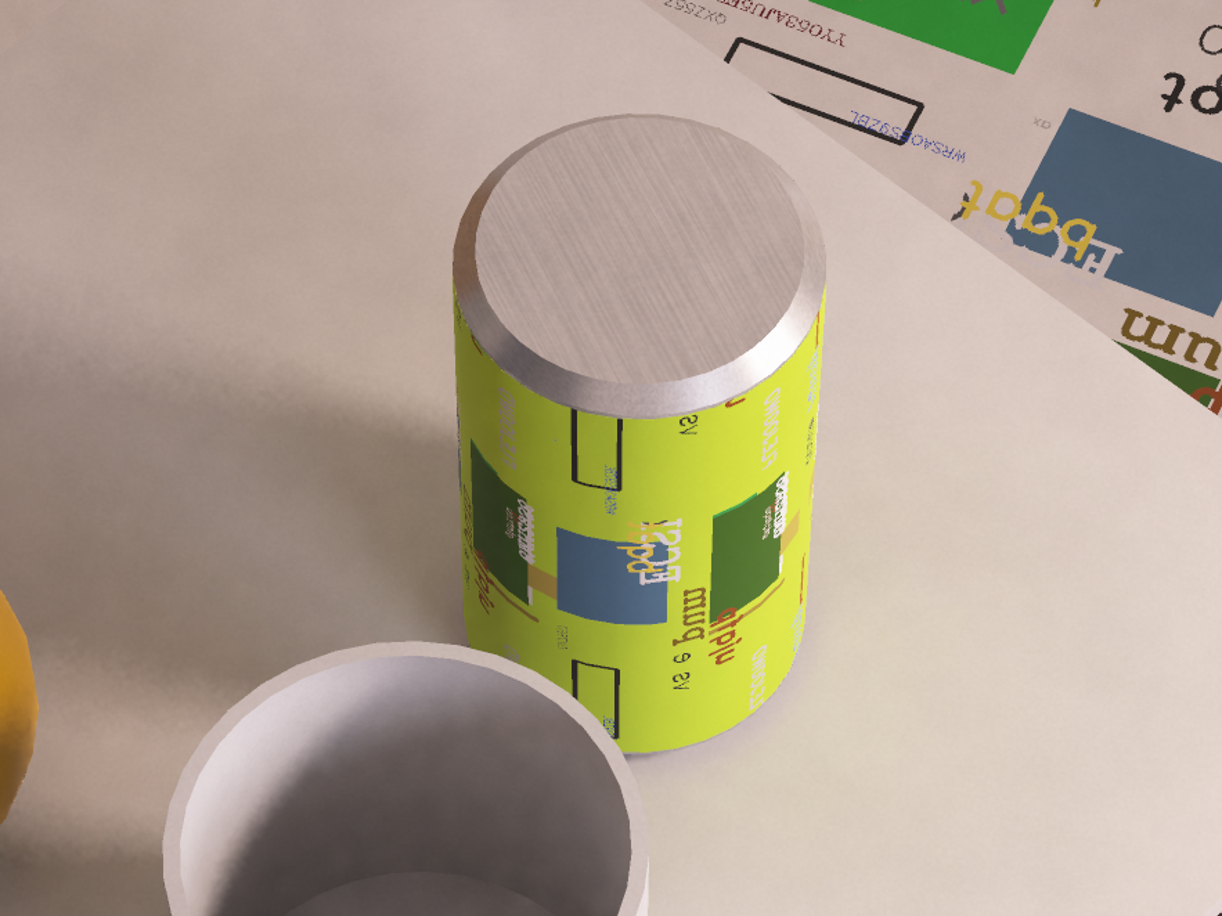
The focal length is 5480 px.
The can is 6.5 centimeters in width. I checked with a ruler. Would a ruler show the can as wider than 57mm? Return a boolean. true
